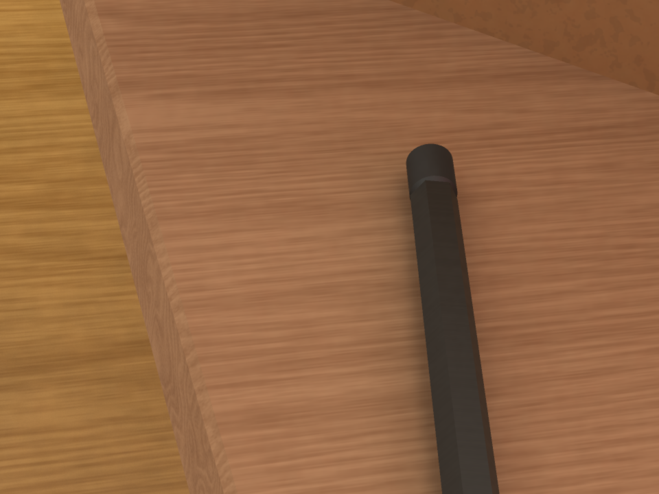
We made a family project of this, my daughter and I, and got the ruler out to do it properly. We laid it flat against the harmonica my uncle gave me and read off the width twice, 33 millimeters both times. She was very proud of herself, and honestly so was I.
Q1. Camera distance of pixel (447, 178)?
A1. 356 millimeters

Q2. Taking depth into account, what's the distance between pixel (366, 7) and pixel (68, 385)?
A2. 748 millimeters

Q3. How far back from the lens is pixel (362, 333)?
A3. 330 millimeters

